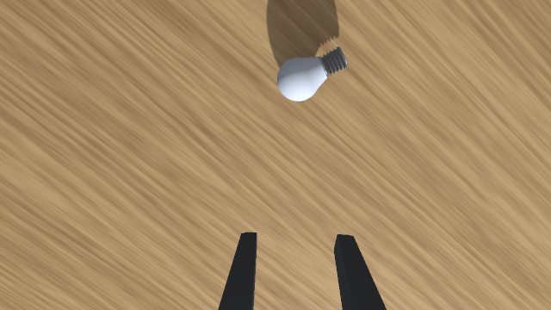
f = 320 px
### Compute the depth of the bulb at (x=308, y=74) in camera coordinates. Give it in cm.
about 18.8 cm

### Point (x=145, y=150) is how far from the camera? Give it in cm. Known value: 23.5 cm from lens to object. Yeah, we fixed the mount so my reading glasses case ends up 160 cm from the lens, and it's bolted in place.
23.5 cm

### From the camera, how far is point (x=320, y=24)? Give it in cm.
about 20.2 cm

